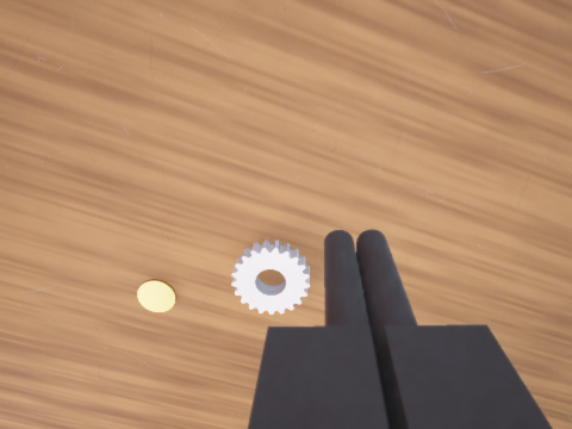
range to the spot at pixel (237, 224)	7.3 inches
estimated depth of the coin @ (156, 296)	7.9 inches
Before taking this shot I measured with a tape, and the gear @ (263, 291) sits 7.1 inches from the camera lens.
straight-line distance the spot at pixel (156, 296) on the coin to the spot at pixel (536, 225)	7.4 inches
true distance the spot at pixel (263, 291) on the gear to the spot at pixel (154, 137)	3.4 inches
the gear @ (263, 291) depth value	7.1 inches
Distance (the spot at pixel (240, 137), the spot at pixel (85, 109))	2.5 inches
